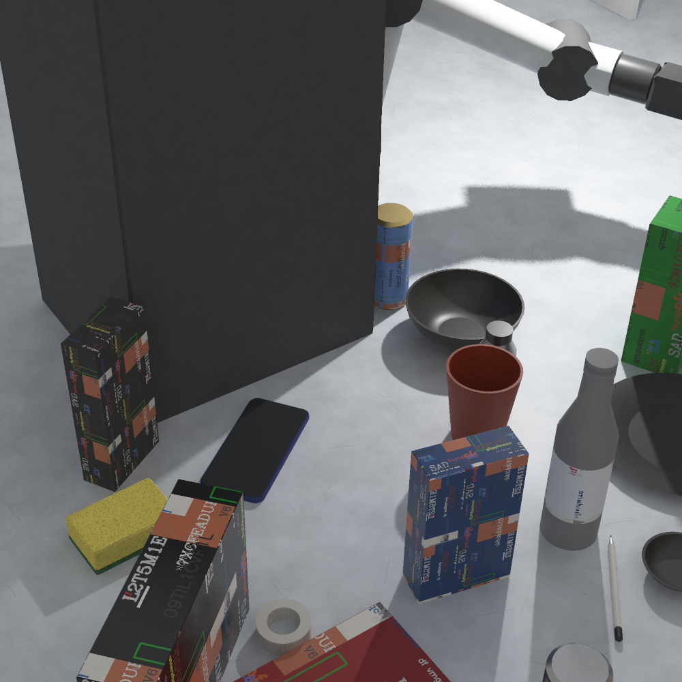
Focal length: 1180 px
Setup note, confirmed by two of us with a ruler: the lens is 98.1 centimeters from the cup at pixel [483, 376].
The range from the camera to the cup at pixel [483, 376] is 98.1 centimeters.
